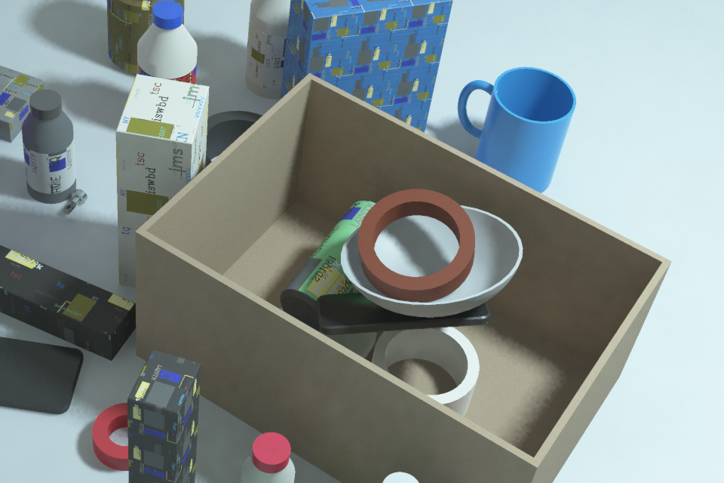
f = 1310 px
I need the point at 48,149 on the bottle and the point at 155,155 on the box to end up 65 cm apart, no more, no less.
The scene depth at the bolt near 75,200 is 132 cm.
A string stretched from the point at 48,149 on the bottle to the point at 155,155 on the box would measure 19 cm.
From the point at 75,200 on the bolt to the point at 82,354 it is 19 cm.
